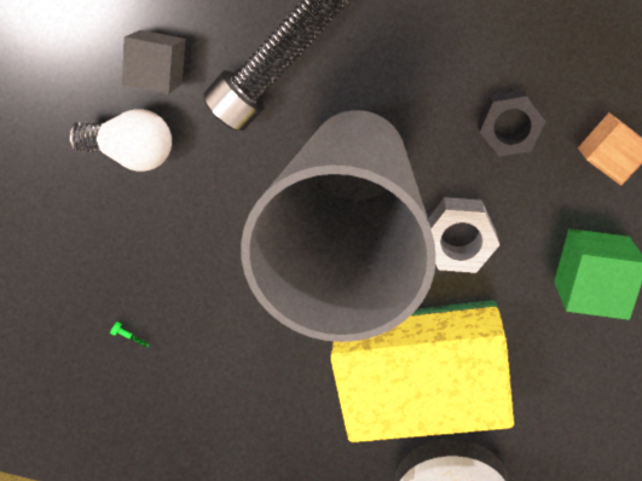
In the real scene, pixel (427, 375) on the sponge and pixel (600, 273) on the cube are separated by 3.8 inches, point to point.
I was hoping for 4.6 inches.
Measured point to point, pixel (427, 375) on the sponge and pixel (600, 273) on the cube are 3.8 inches apart.
